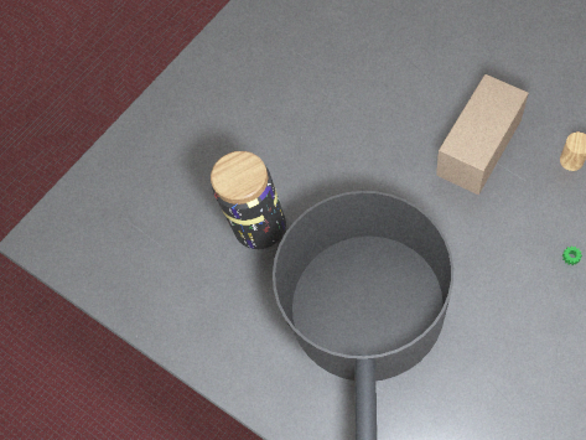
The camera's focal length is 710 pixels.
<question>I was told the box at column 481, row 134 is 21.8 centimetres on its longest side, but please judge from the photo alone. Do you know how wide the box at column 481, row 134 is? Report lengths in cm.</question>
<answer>The physical width of the box at column 481, row 134 comes out to 7 centimetres.</answer>
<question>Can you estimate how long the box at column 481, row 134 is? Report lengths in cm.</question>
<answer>The span of the box at column 481, row 134 along its longest direction is 14.7 centimetres.</answer>
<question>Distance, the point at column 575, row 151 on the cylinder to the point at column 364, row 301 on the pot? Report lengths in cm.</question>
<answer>A straight line from the point at column 575, row 151 on the cylinder to the point at column 364, row 301 on the pot would be 33.4 centimetres long.</answer>
